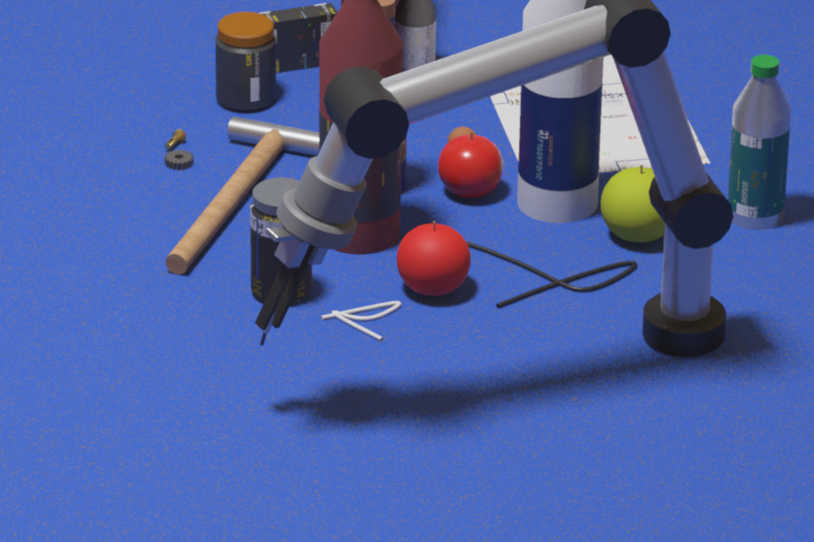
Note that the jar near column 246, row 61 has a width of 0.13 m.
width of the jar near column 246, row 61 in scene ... 0.13 m
